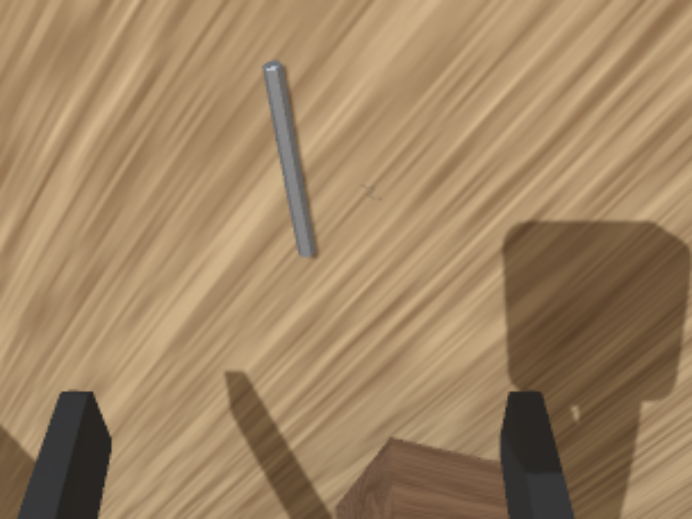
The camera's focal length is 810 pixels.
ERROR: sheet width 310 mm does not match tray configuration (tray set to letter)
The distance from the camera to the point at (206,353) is 197 mm.
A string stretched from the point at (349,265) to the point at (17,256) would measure 77 mm.
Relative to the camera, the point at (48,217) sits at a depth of 170 mm.
